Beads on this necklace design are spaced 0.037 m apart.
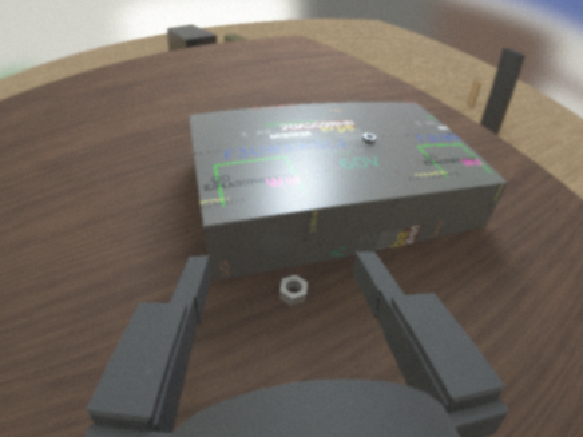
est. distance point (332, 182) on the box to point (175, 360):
0.157 m
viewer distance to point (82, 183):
0.292 m
